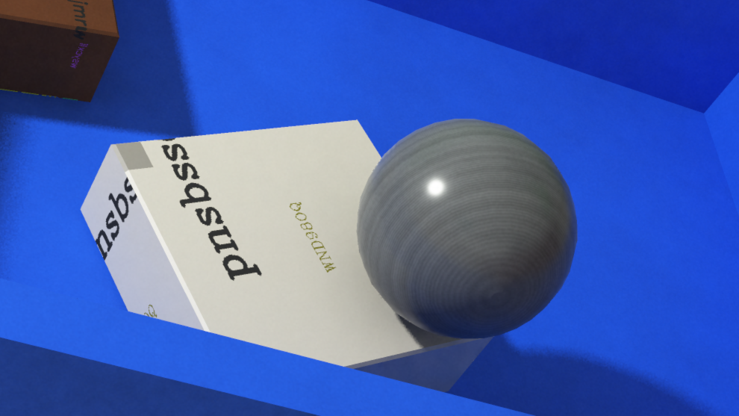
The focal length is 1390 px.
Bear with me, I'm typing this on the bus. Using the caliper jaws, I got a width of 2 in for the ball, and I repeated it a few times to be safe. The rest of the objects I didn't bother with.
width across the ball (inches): 2
